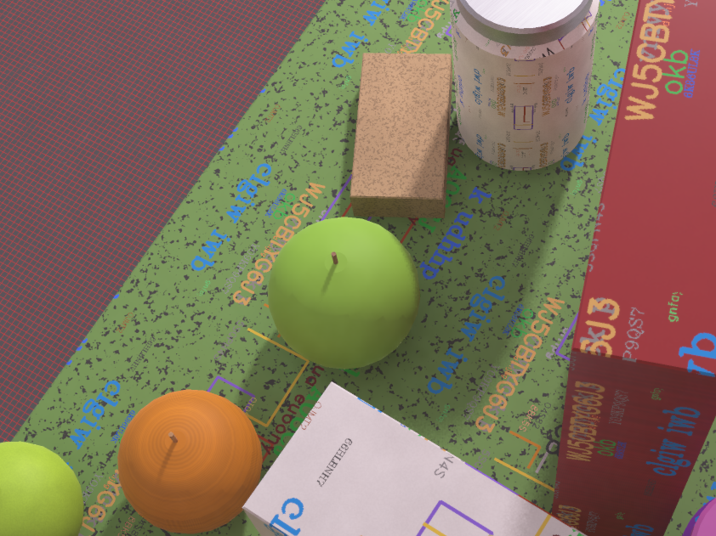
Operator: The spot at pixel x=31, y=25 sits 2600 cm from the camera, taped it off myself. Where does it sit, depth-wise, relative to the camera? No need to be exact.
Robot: Roughly 203 cm. The 2600 cm figure must have the wrong number or unit.
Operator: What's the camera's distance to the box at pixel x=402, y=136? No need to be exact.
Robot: About 78 cm.
